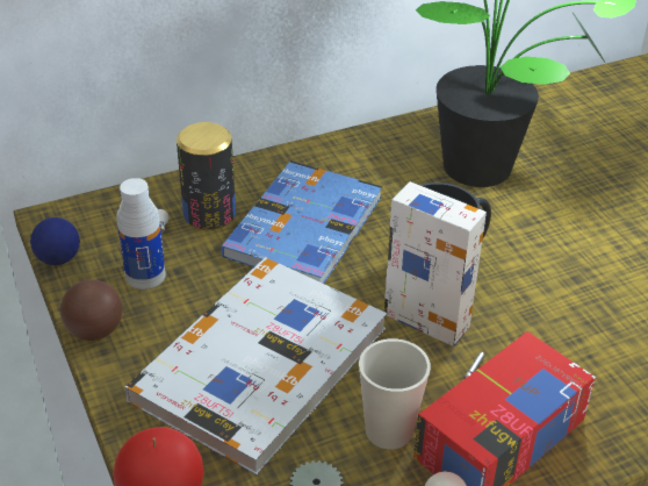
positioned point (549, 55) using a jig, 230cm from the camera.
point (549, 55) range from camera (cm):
230
